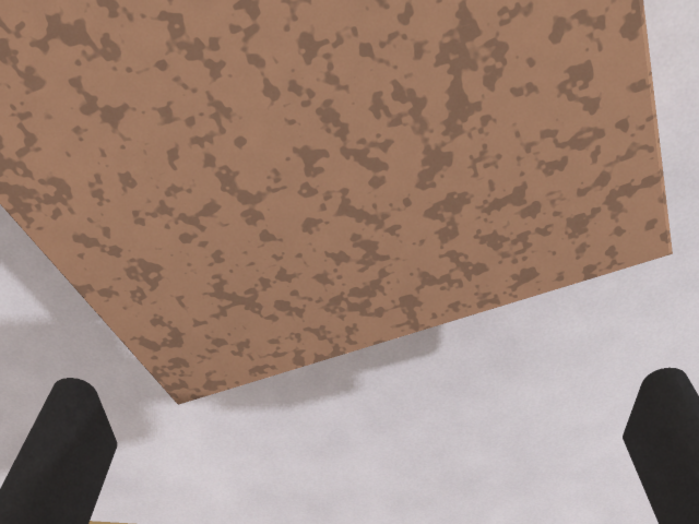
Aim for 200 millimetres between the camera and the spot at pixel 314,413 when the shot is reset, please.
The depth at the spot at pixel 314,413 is 180 millimetres.
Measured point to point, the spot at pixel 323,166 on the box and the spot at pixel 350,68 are 15 millimetres apart.
